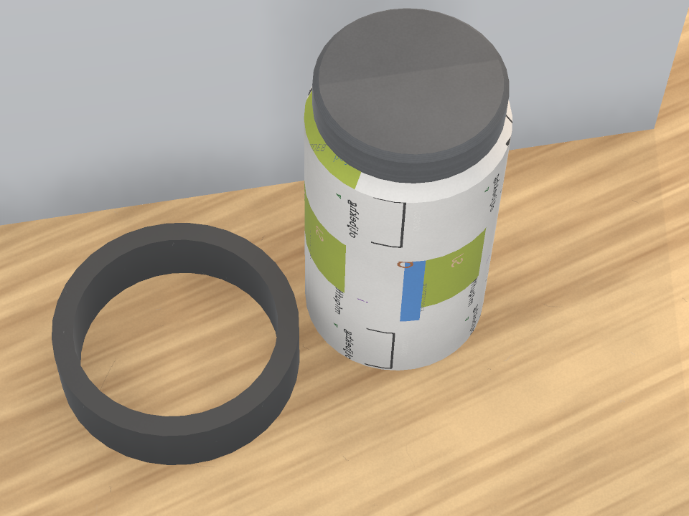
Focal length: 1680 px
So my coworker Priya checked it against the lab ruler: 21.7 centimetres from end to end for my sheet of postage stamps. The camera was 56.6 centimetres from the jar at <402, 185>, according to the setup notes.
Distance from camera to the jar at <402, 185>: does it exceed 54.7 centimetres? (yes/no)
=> Yes.
